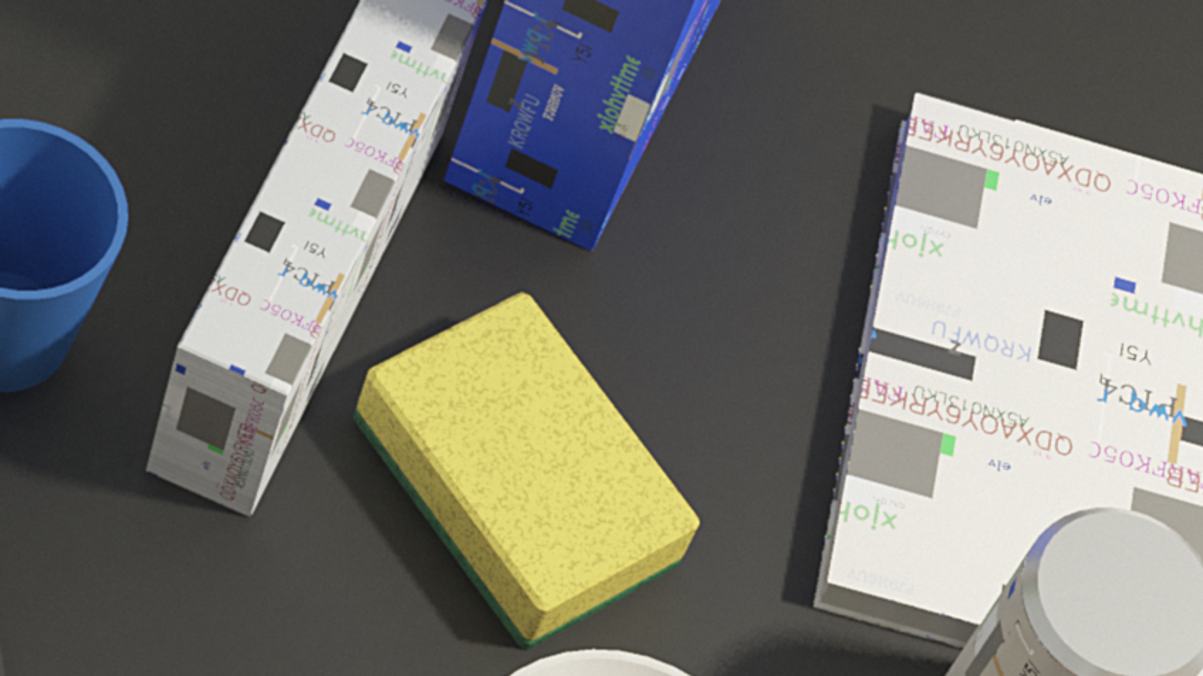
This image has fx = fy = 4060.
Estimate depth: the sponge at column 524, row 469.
1.35 m
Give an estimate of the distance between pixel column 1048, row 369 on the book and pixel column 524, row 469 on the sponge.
0.2 m
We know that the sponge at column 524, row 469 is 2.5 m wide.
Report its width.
That 2.5 m doesn't fit this picture. I'd estimate 0.07 m.
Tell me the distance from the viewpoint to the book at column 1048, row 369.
1.43 m
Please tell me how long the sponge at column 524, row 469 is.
0.11 m
